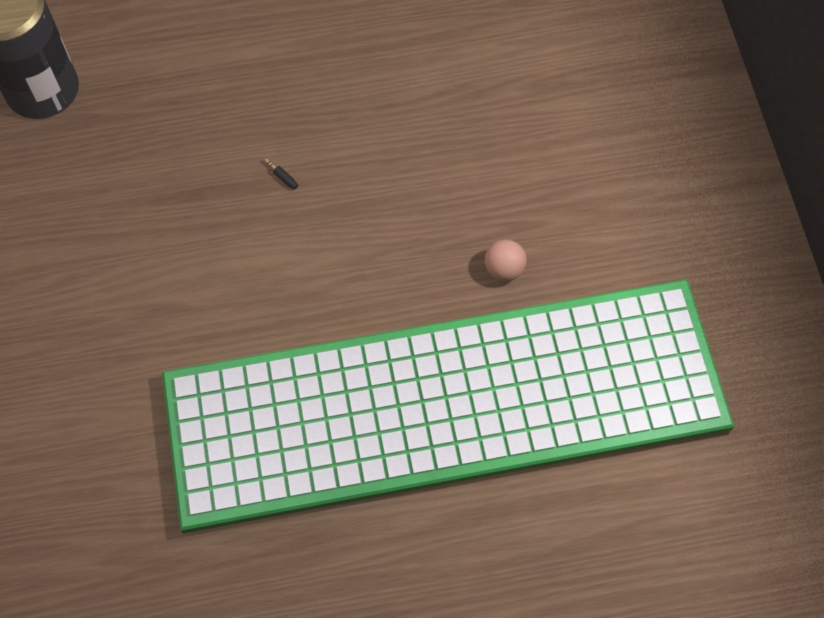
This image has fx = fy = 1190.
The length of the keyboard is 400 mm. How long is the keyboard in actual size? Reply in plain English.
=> It's 400 mm long.
